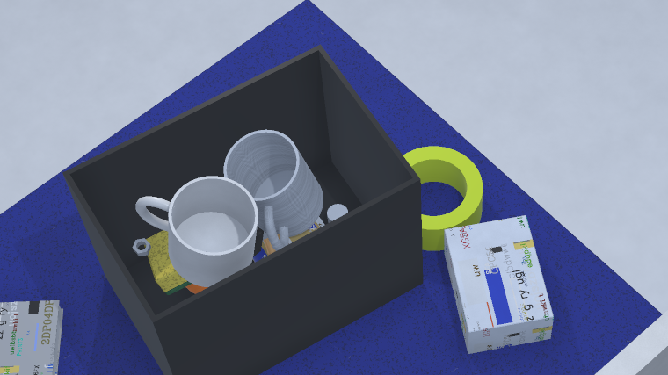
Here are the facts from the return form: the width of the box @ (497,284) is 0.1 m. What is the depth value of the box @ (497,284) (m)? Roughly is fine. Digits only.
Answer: 1.6
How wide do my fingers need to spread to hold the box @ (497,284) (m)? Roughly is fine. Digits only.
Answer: 0.1
